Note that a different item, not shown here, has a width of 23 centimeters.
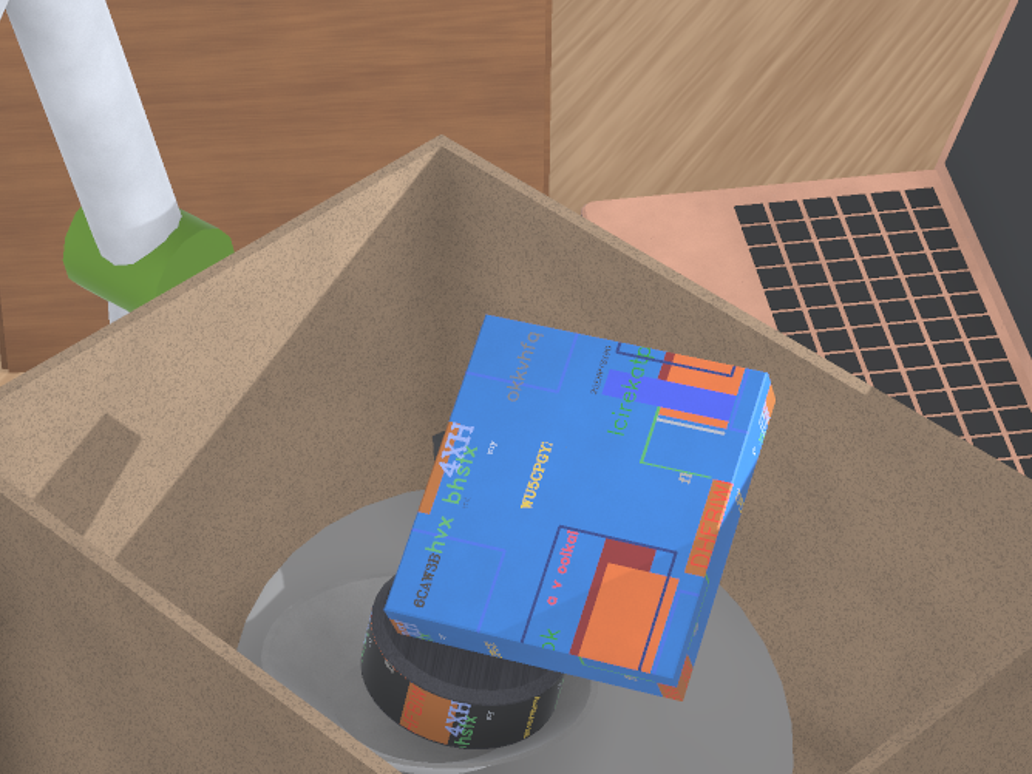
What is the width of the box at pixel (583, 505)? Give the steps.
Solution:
Distance from the camera ~ 143.5 cm
Edges: (436, 458), (729, 548)
Span in pixels = sqrt((729 - 436)**2 + (548 - 458)**2) = 307 px
Focal length ~ 3520 px
Physical span = distance from the camera * span in pixels / focal length = 143.5 * 307 / 3520 = 12.5 cm
